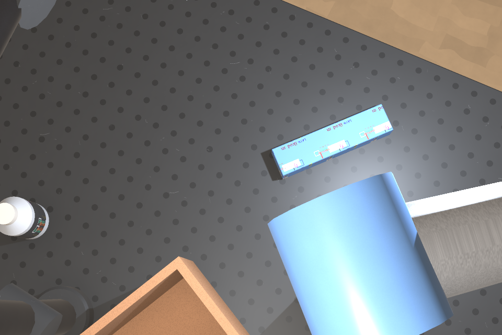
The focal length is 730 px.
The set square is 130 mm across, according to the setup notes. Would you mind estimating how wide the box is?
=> 46 mm.
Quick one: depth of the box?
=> 1089 mm.
